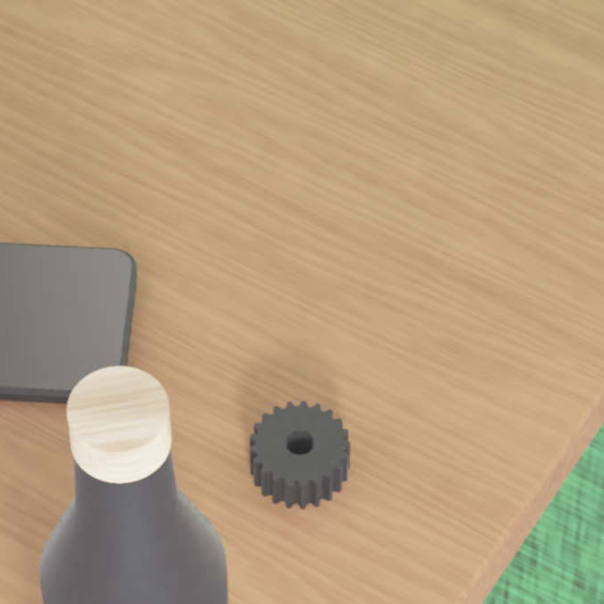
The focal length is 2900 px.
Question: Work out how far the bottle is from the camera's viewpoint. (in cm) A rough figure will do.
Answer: 89

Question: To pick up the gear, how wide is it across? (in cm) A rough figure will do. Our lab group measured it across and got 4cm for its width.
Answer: 4

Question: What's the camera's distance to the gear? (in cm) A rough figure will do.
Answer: 119

